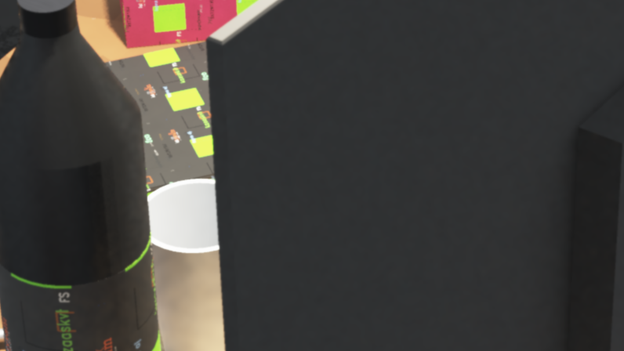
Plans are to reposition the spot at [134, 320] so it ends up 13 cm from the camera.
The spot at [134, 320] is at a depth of 137.2 cm.
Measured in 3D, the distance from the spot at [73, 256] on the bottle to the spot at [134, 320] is 6.6 cm.
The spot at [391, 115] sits 106.8 cm from the camera.
